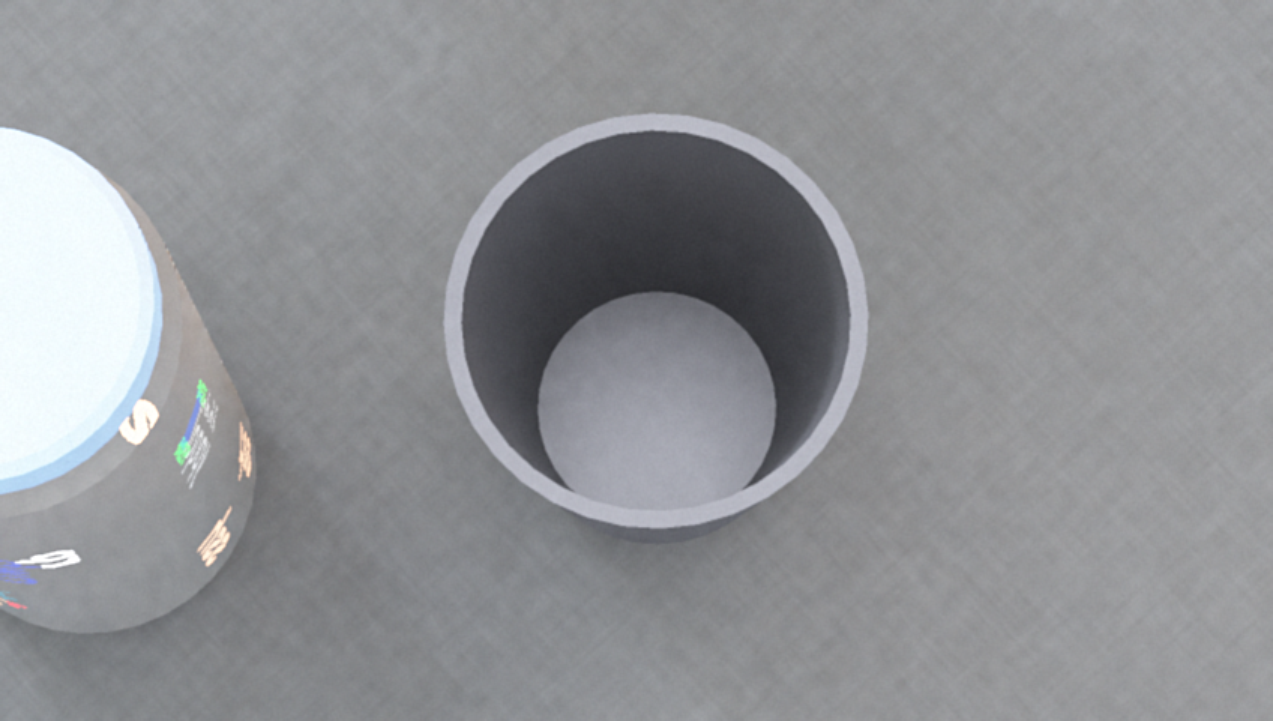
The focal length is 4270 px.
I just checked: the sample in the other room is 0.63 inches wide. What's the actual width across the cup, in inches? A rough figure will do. 3
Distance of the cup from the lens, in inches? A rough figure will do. 32
